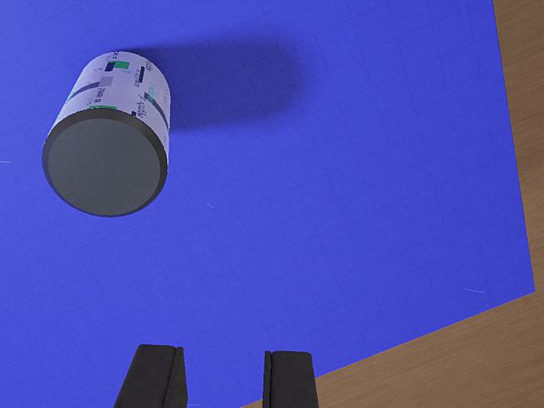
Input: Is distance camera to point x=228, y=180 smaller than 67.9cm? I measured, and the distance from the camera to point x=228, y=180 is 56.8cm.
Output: Yes.
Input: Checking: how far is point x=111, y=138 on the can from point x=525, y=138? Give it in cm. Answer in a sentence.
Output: It comes to 152.5cm.
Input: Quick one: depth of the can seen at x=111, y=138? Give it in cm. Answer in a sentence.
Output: The camera is 35.4cm from the can seen at x=111, y=138.
